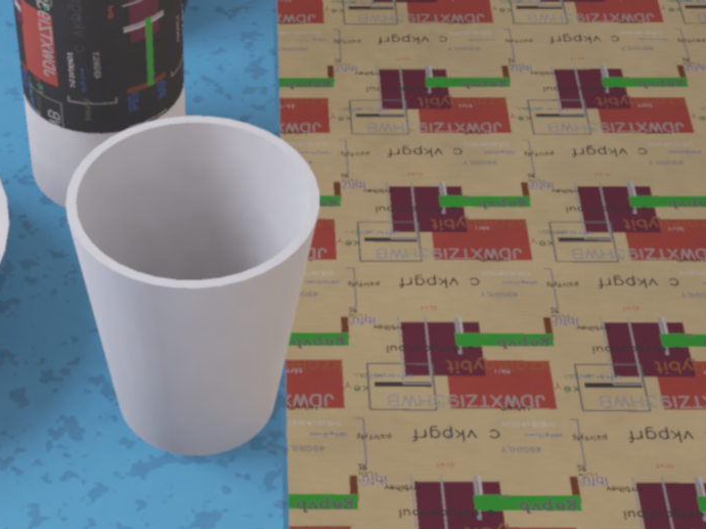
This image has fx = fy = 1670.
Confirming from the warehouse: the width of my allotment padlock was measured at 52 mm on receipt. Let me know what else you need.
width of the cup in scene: 69 mm.
